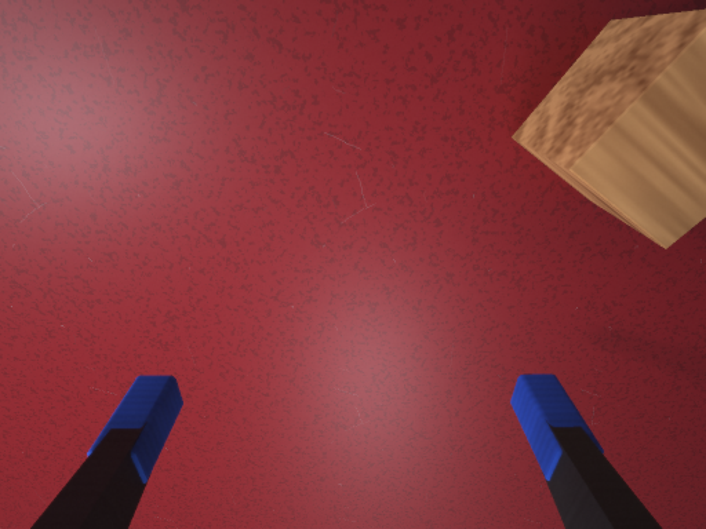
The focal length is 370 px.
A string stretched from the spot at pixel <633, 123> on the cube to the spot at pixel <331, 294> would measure 14.6 centimeters.
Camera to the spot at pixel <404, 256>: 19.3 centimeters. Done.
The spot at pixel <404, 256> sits 19.3 centimeters from the camera.
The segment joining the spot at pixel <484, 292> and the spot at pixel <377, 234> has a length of 6.9 centimeters.
